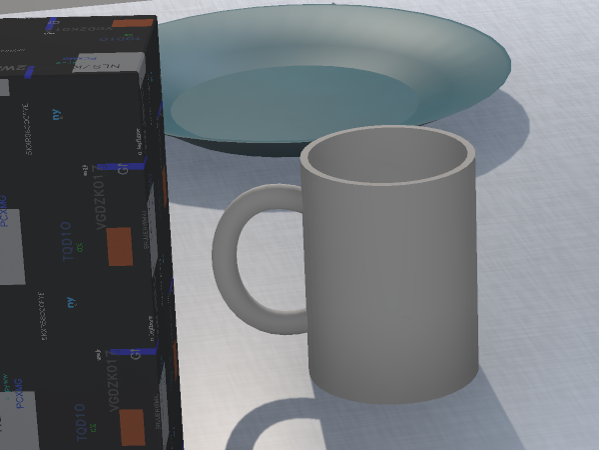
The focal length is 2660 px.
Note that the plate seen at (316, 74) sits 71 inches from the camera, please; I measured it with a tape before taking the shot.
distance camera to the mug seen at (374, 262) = 51.4 inches
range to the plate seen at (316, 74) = 71 inches
